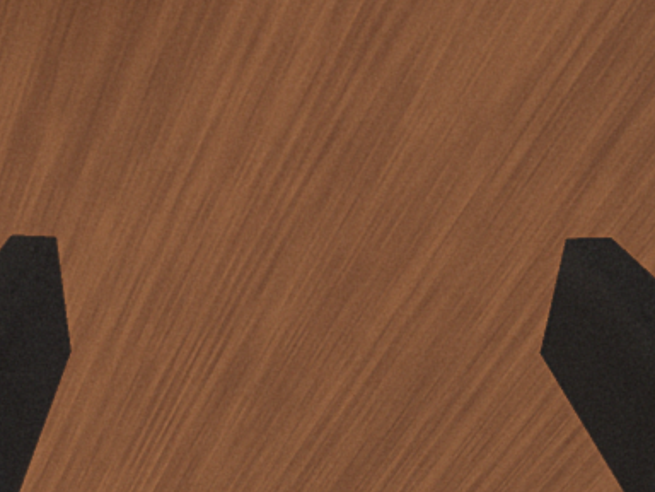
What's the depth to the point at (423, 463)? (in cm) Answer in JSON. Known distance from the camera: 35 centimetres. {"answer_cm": 35}
